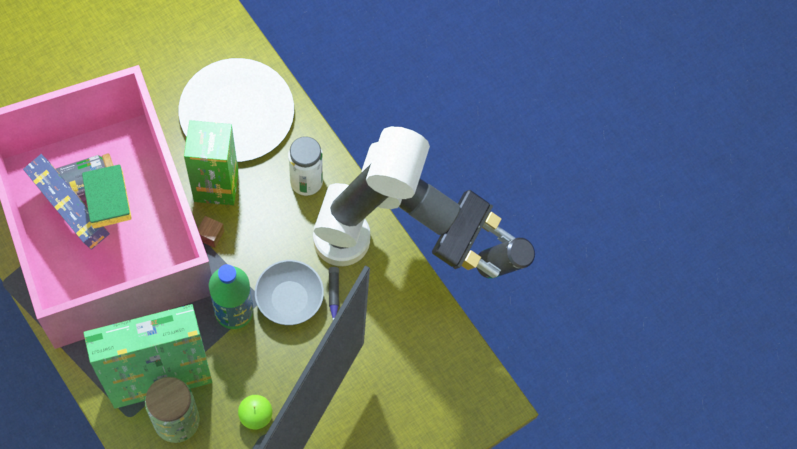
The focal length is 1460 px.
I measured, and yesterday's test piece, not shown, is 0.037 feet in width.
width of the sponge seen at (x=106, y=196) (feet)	0.2
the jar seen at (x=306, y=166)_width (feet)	0.2
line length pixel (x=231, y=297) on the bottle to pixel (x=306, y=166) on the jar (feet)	0.9
